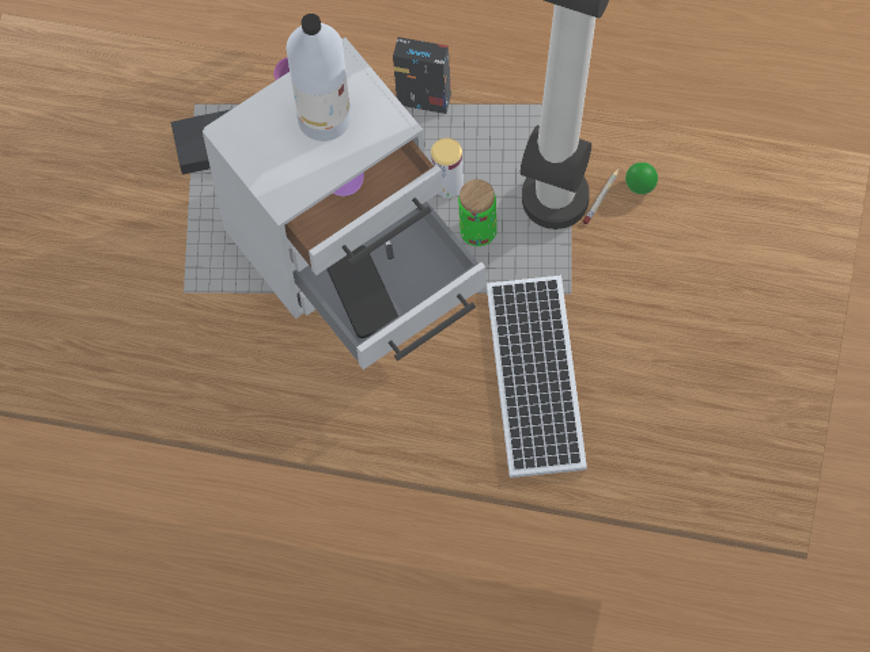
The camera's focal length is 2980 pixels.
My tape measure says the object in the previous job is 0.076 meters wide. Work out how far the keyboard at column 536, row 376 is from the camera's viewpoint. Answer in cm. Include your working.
Actual size: about 12.9 cm
Edges: (497, 381), (573, 372)
Size in the image = sqrt((573 - 497)^2 + (381 - 372)^2) = 77 px
Distance = focal length * actual size / size in the image = 2980 * 12.9 / 77 = 499.2 cm
